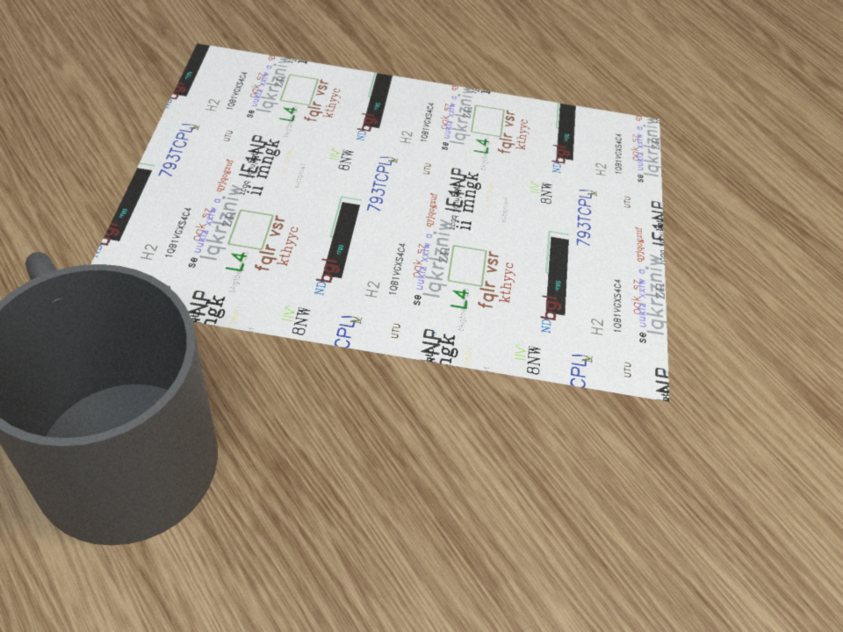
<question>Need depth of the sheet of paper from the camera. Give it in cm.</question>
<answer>roughly 48.5 cm</answer>
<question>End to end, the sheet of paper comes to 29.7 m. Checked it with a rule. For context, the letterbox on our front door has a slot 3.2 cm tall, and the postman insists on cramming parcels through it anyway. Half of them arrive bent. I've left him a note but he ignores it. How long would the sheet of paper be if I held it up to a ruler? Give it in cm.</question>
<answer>About 29.7 cm, going by the photo. Is 29.7 m a typo?</answer>
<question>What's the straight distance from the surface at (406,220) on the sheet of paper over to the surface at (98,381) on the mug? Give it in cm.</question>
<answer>roughly 18.3 cm</answer>
